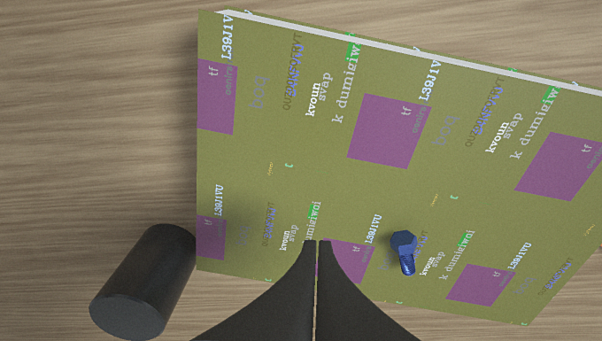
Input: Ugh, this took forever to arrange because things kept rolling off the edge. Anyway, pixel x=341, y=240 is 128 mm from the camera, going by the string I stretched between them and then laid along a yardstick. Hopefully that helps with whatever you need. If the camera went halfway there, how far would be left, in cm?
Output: 6.4 cm
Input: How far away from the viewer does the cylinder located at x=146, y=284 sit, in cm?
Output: 13.5 cm
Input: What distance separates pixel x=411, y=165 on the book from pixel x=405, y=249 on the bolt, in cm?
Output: 3.3 cm
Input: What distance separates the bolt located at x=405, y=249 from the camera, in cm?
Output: 11.5 cm
